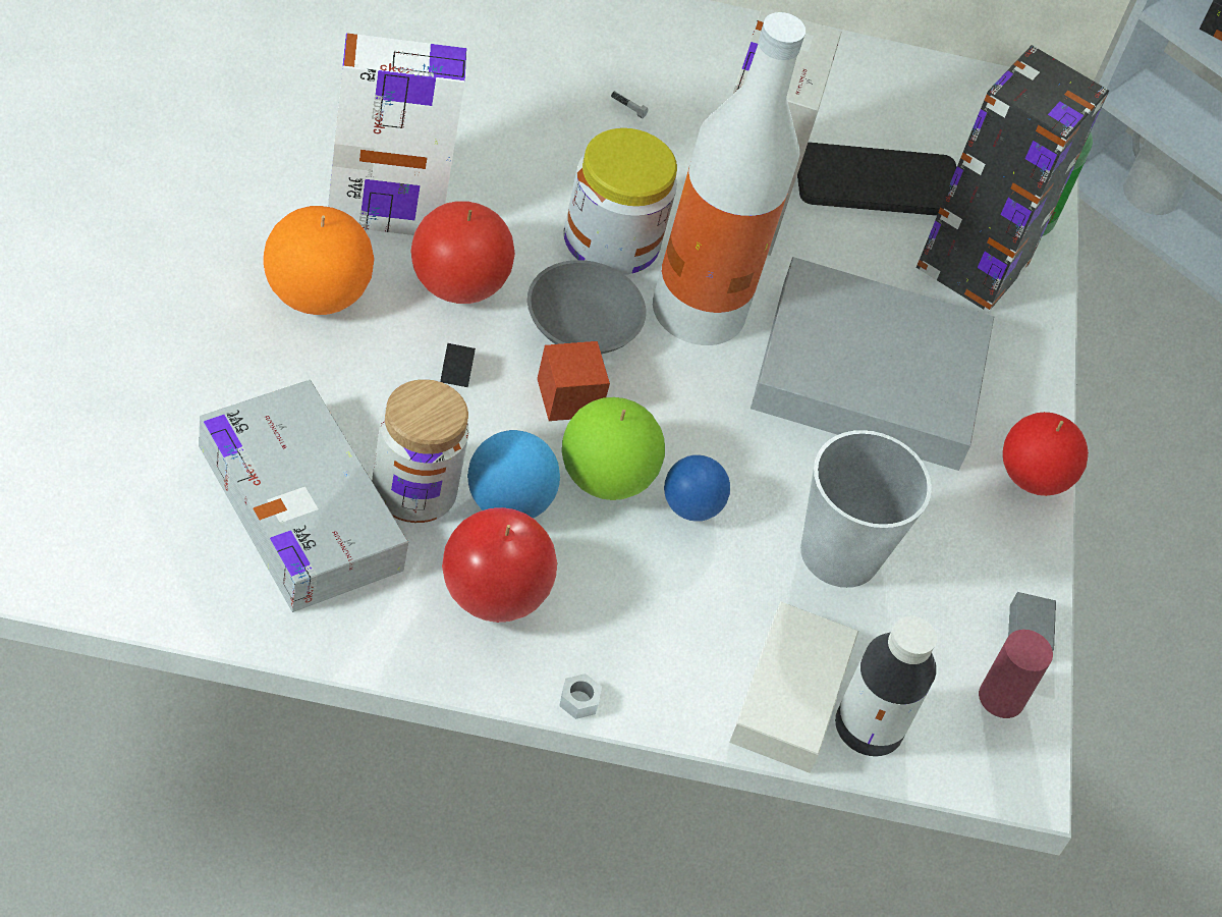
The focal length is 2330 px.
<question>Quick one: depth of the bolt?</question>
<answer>Relative to the camera, the bolt sits at a depth of 1.97 meters.</answer>
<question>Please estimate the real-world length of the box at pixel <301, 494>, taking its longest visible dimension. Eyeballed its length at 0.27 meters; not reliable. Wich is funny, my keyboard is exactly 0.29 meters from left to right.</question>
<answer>The true length of the box at pixel <301, 494>, not its pixel size, is 0.16 meters.</answer>
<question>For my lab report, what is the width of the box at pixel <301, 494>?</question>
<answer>The physical width of the box at pixel <301, 494> comes out to 0.09 meters.</answer>
